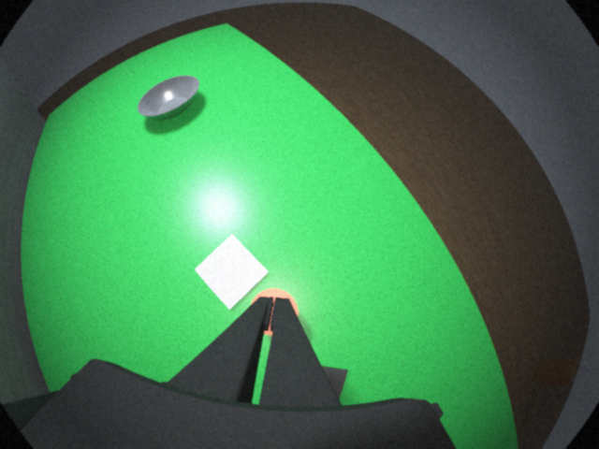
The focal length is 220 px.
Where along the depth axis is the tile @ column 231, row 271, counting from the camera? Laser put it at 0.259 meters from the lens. 0.259 meters
